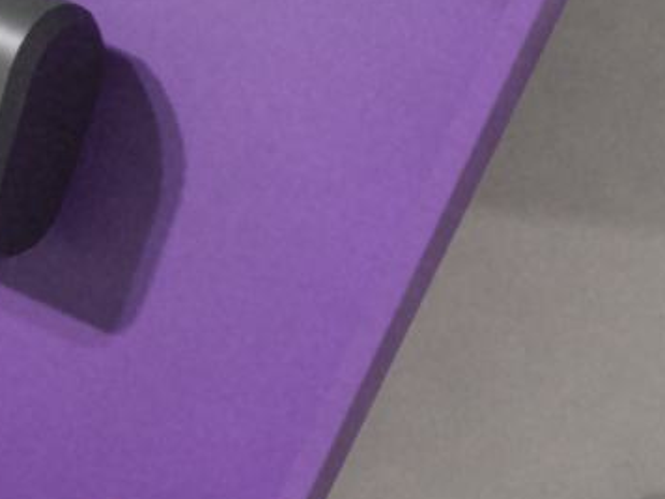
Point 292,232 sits 13 cm from the camera.
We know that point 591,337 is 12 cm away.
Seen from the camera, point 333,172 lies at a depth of 12 cm.
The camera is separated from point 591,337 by 12 cm.
